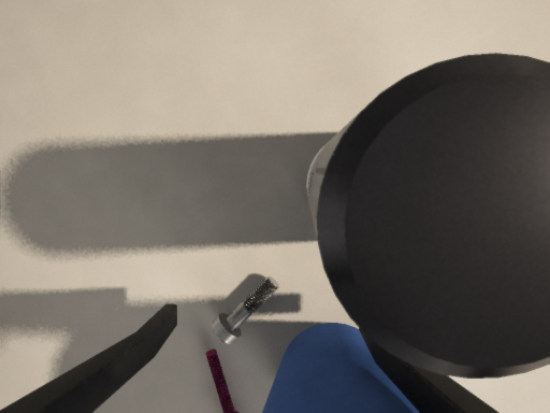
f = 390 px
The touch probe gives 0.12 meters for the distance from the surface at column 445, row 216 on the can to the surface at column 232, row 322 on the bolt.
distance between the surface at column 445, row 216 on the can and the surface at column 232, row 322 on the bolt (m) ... 0.12
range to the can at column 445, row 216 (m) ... 0.047
